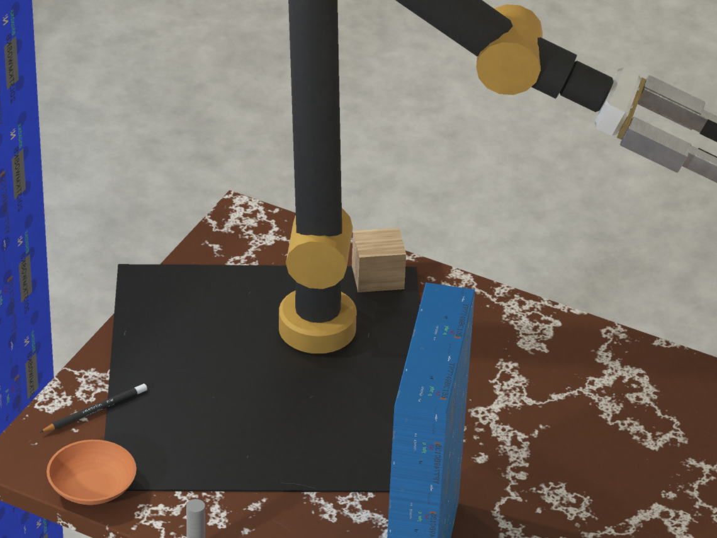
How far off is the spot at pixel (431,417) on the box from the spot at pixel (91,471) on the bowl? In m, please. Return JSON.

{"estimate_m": 0.52}

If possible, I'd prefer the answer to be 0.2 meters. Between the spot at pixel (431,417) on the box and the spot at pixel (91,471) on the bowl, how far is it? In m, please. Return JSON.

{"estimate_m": 0.52}

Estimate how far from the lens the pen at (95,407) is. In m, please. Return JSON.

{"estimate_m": 2.93}

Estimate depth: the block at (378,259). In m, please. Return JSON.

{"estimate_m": 3.09}

